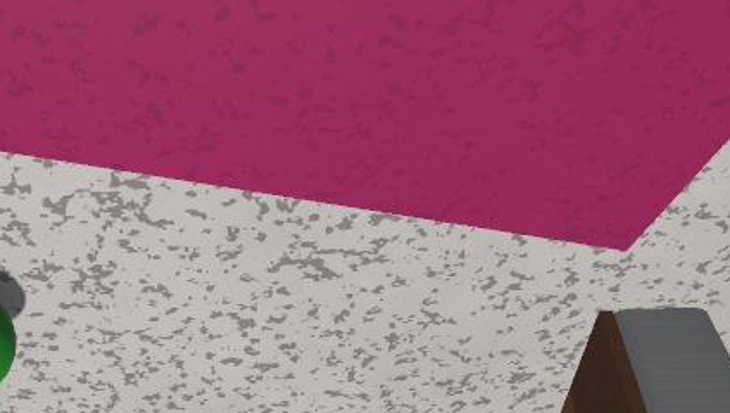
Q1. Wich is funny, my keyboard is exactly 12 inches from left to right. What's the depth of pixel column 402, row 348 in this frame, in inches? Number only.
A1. 14.7

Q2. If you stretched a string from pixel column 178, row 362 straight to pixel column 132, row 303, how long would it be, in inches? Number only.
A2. 1.7

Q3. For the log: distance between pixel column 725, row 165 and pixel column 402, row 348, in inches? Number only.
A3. 5.1

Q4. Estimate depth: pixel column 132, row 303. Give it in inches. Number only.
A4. 13.1

